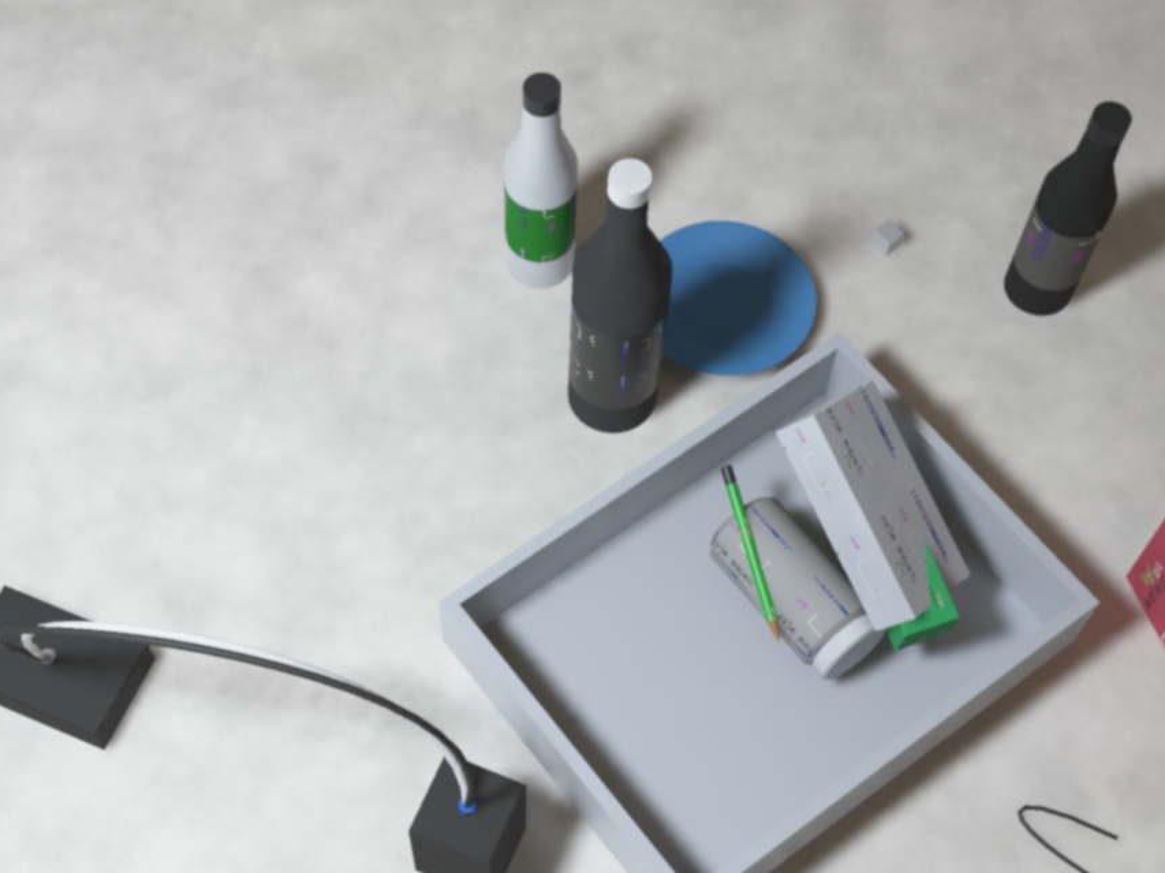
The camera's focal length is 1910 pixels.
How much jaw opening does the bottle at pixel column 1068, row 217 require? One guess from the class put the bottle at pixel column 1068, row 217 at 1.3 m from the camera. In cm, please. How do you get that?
Distance from the camera: about 152.4 cm
Edges: (1039, 192), (1106, 223)
Span in the image = sqrt((1106 - 1039)^2 + (223 - 192)^2) = 74 px
True span = distance from the camera * span in the image / focal length = 152.4 * 74 / 1910 = 5.9 cm
